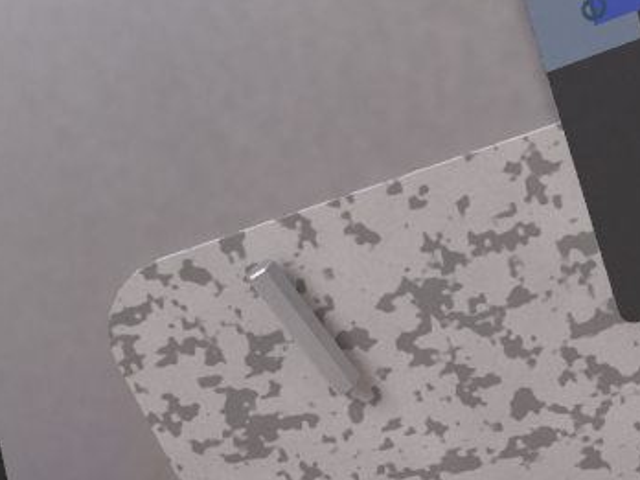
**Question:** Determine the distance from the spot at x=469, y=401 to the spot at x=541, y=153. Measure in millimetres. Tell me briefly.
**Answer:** Between the spot at x=469, y=401 and the spot at x=541, y=153, the distance is 56 mm.

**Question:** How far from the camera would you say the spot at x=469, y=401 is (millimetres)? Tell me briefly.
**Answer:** The z-distance from the camera to the spot at x=469, y=401 is 178 mm.

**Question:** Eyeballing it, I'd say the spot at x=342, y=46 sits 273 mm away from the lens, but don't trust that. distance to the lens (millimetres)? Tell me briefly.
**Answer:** In camera coordinates, the spot at x=342, y=46 has a depth of 155 mm.

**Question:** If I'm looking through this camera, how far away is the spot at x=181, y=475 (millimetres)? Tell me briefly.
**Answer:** The camera sees the spot at x=181, y=475 at a depth of 188 mm.

